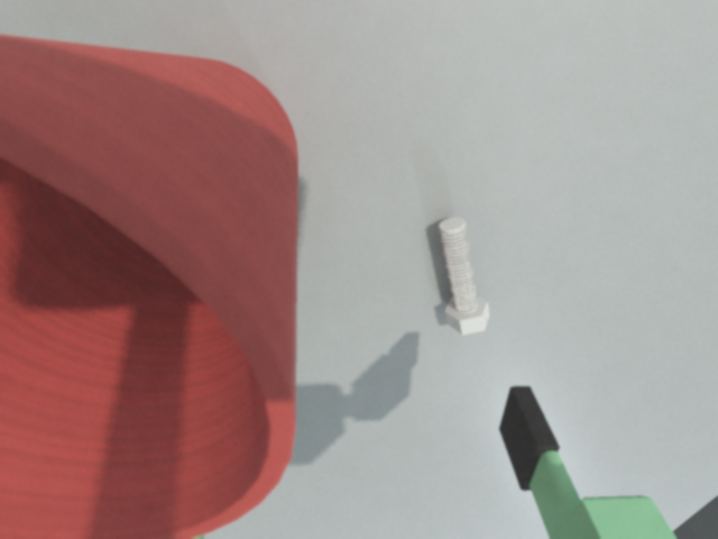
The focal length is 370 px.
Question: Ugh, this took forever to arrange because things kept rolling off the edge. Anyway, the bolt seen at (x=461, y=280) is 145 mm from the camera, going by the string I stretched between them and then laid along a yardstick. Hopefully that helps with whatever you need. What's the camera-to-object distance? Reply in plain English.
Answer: Depth: 145 mm.

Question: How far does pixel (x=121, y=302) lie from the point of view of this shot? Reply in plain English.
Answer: The camera is 100 mm from pixel (x=121, y=302).

